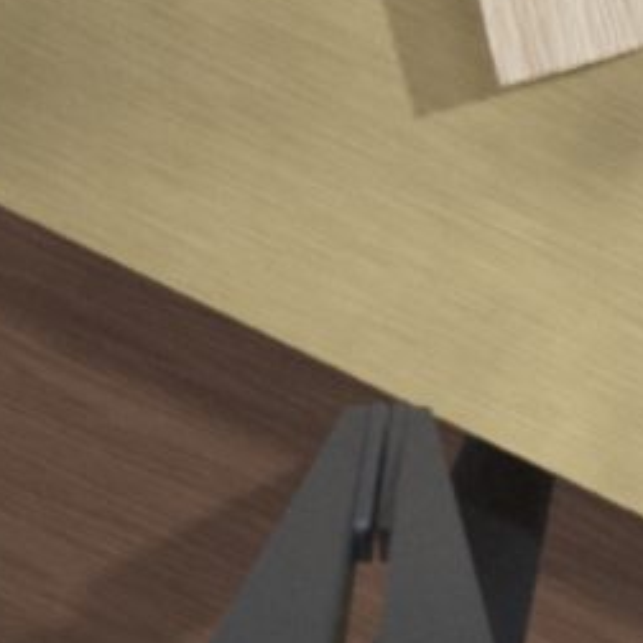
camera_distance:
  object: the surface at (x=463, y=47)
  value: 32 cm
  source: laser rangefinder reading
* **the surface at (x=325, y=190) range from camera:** 35.2 cm
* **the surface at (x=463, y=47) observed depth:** 32 cm
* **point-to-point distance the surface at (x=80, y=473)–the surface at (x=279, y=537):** 120.9 cm
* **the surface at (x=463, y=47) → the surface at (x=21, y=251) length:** 94.4 cm
